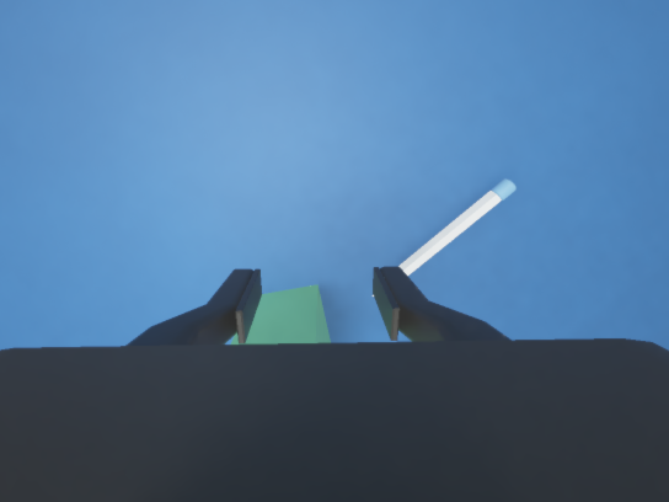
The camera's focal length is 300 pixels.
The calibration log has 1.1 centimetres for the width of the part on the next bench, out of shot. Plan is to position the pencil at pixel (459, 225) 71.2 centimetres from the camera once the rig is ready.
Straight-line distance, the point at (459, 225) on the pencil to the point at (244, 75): 17.2 centimetres.
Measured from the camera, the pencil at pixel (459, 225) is 21 centimetres away.
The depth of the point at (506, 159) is 20.6 centimetres.
